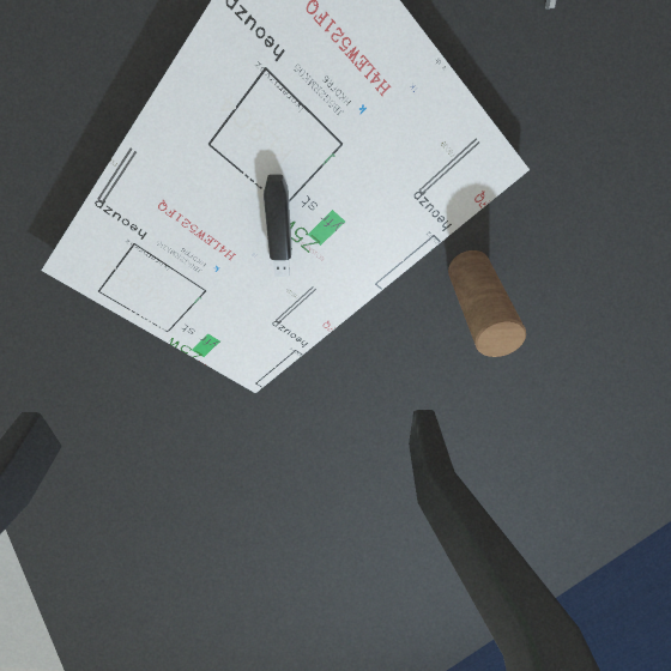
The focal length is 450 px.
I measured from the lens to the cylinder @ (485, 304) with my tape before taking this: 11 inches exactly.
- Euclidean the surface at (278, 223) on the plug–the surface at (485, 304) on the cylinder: 5.4 inches
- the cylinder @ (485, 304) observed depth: 11 inches
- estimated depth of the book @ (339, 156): 10.3 inches
